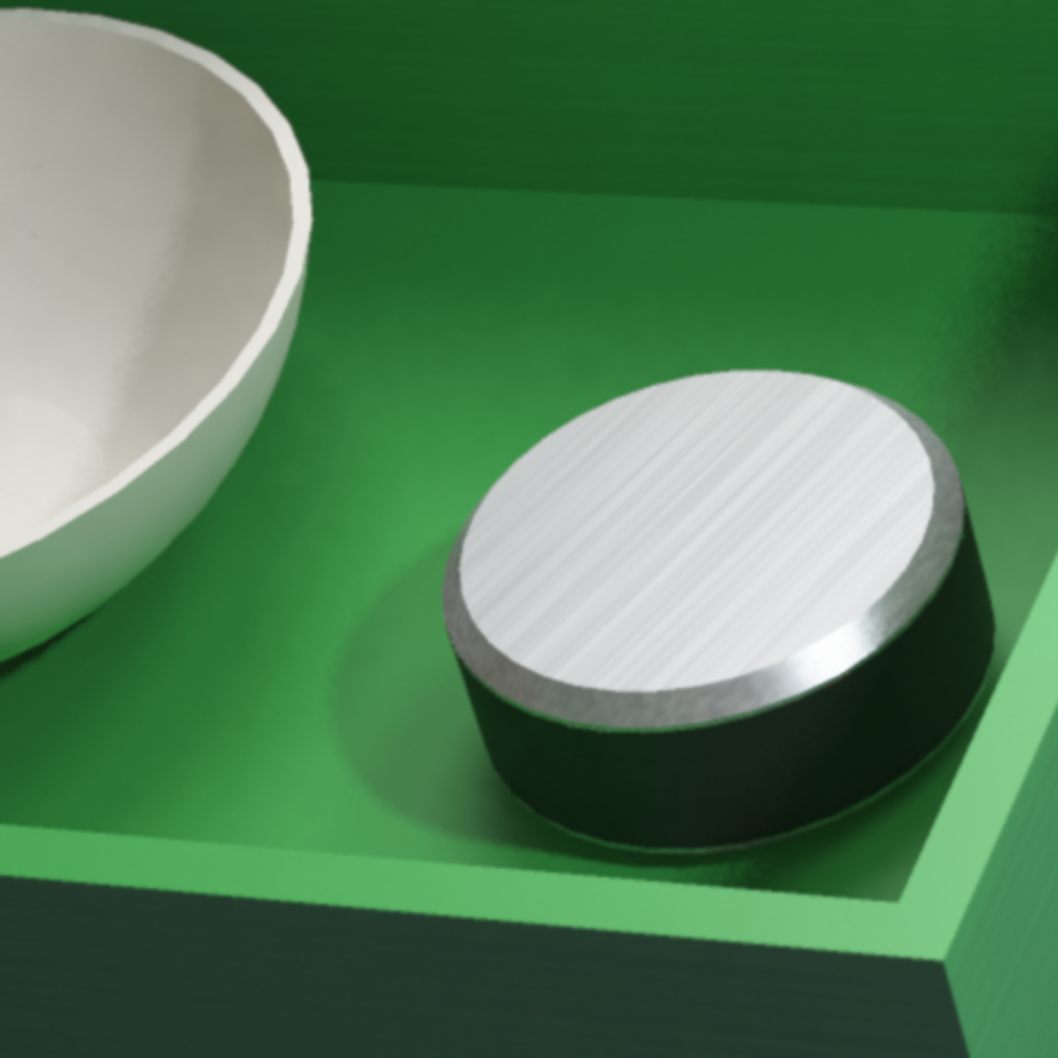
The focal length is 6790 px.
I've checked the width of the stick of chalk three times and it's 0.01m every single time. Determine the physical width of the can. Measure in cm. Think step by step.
Depth: about 106.9 cm
Edge pixels: (464, 679), (978, 545)
Size in pixels = sqrt((978 - 464)^2 + (679 - 545)^2) = 531 px
True size = depth * size in pixels / focal length = 106.9 * 531 / 6790 = 8.4 cm
